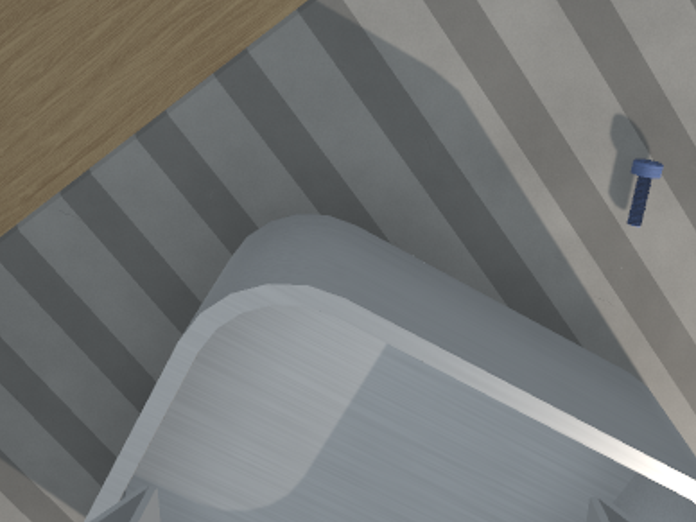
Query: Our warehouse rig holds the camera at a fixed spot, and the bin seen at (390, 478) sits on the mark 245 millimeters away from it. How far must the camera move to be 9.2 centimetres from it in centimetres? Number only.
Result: 15.3
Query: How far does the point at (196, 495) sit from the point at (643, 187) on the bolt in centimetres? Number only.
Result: 17.6
